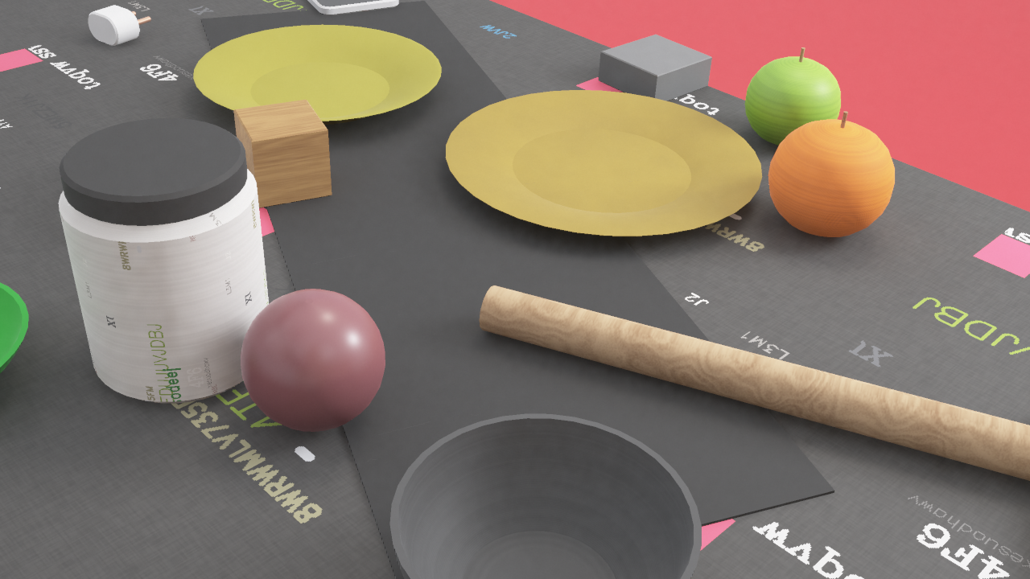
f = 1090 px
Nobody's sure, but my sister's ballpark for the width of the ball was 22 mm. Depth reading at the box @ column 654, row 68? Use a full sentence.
In camera coordinates, the box @ column 654, row 68 has a depth of 845 mm.
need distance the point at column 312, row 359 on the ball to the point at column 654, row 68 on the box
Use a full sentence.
The direct distance between the point at column 312, row 359 on the ball and the point at column 654, row 68 on the box works out to 463 mm.
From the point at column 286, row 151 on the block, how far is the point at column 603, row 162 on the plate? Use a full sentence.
A straight line from the point at column 286, row 151 on the block to the point at column 603, row 162 on the plate would be 218 mm long.
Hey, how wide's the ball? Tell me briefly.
The width across the ball works out to 65 mm.
